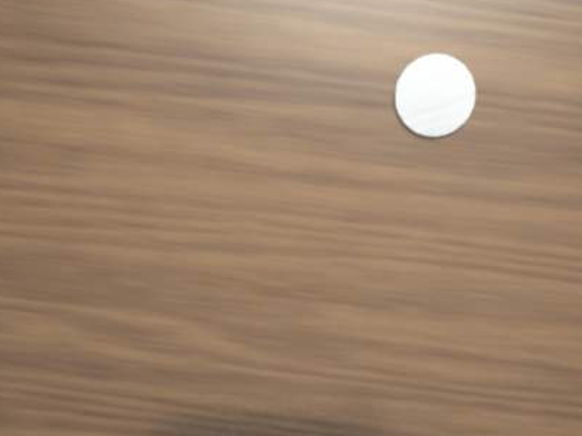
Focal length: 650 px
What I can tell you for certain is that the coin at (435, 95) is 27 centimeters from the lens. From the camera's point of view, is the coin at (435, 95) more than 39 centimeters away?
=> no
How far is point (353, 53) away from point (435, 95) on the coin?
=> 3.8 centimeters
